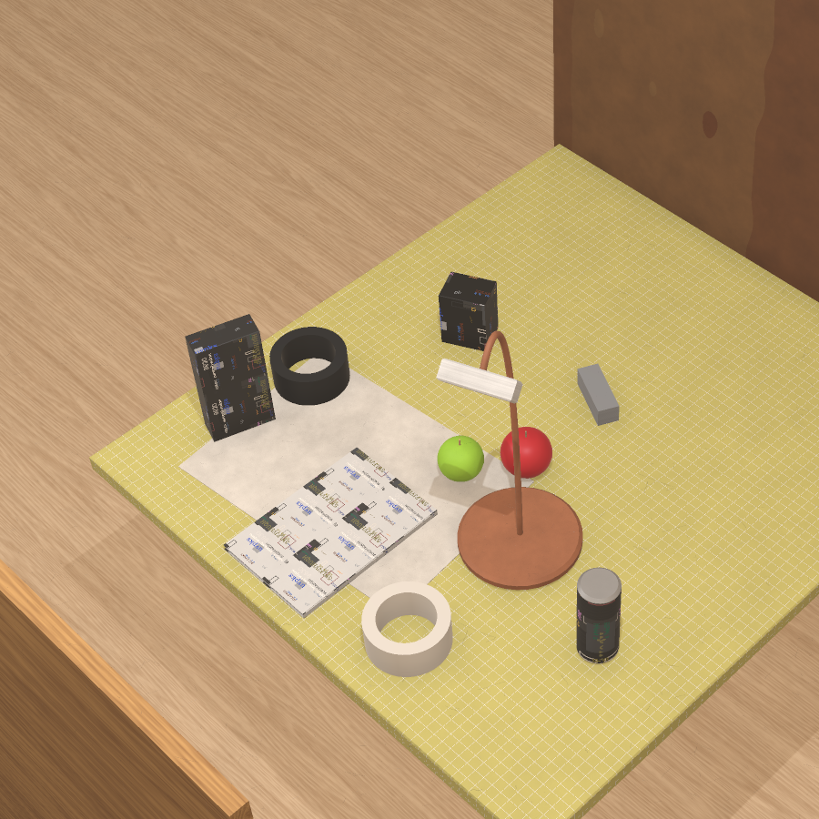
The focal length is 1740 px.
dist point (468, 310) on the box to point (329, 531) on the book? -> 0.39 meters
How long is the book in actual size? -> 0.23 meters
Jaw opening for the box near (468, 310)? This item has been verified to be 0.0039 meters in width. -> I think there's been a mix-up: it looks like 0.09 meters, not 0.0039 meters.
